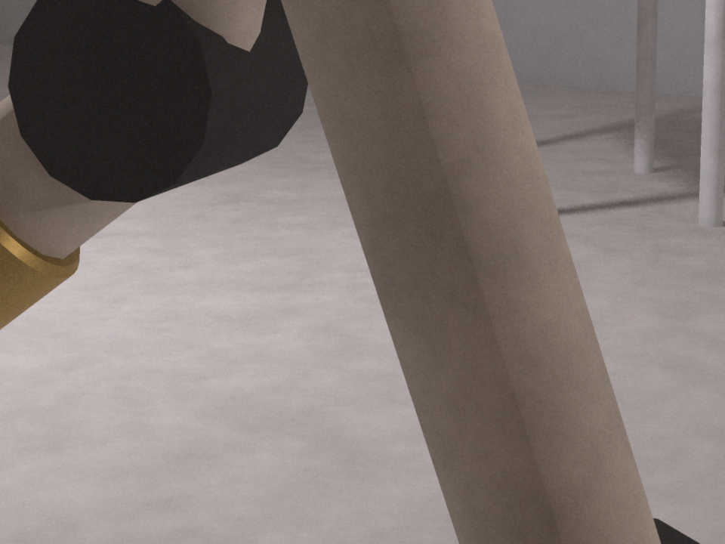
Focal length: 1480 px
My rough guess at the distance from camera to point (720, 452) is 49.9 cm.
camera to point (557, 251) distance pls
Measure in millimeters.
roughly 415 mm
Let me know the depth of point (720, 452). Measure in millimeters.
roughly 1011 mm
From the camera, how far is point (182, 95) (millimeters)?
roughly 468 mm
